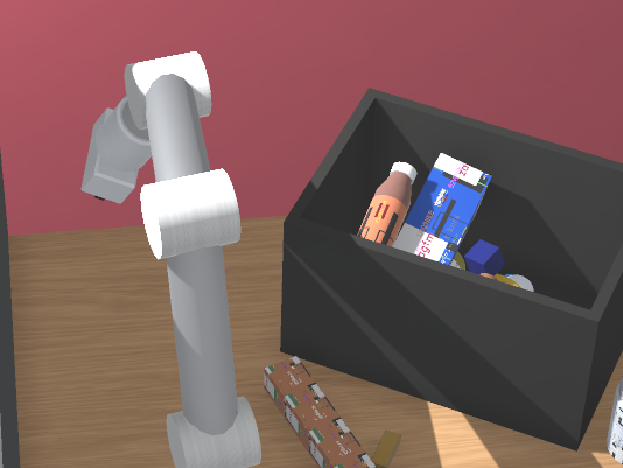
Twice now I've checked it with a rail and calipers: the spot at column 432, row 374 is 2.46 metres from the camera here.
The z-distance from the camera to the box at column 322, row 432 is 2.41 metres.
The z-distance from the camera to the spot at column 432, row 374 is 2.46 metres.
